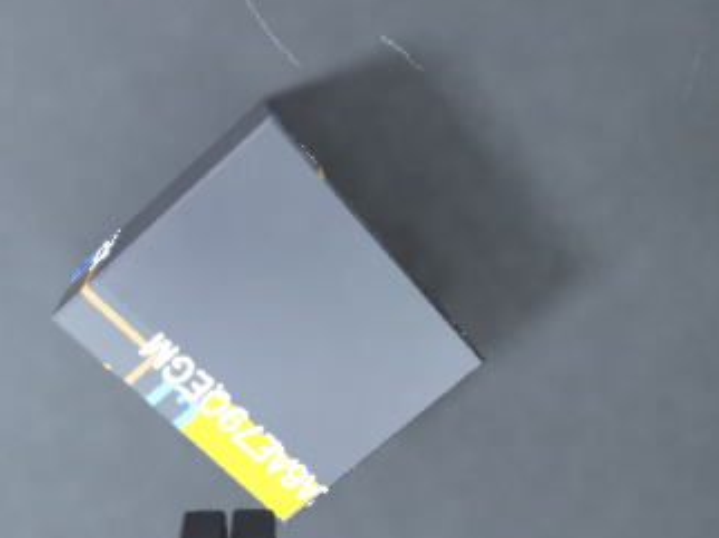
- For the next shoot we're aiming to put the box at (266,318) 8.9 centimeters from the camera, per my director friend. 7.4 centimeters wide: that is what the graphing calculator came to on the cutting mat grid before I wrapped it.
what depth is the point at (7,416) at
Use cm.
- about 17.3 centimeters
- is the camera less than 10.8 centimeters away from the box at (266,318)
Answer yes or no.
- no
